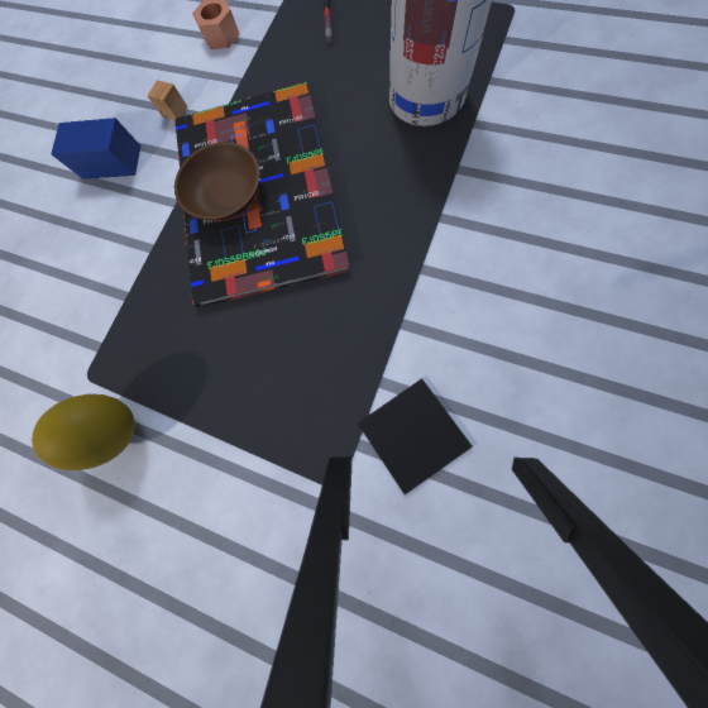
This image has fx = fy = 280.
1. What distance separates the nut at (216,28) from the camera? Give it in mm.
Approximately 299 mm.
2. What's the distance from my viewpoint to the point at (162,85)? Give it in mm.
Maybe 285 mm.
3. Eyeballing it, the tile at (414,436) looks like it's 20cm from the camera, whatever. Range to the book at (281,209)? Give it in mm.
Looks like 257 mm.
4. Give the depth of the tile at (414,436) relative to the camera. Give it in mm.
The tile at (414,436) sits about 215 mm away.
